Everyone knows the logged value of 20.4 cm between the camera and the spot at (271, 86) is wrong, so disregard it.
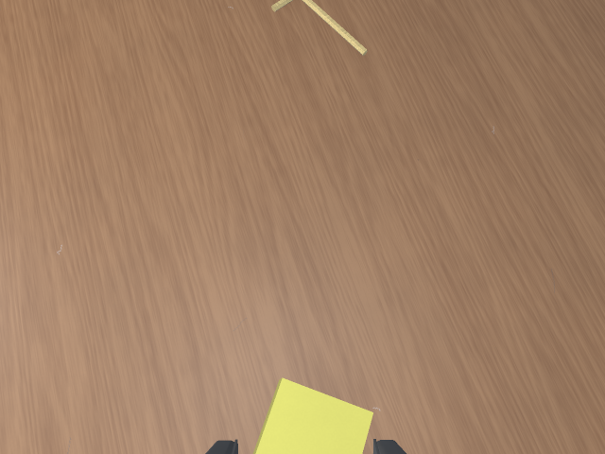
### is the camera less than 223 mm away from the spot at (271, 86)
No.

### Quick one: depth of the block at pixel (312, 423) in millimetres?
181

